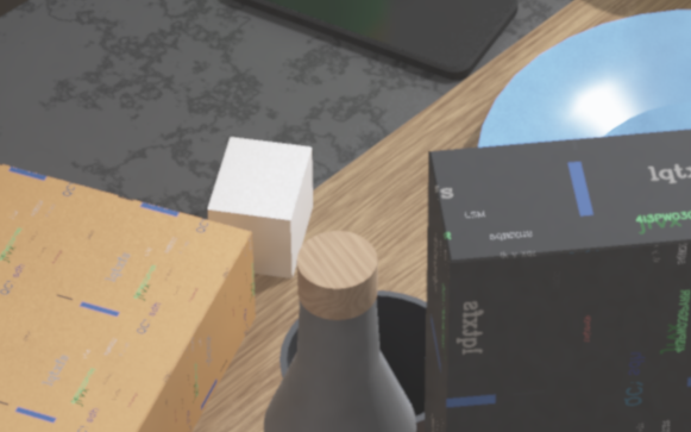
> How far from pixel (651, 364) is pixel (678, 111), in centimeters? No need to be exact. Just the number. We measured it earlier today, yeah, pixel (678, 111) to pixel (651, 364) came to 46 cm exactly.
46
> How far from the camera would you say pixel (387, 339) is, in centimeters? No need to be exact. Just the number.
138
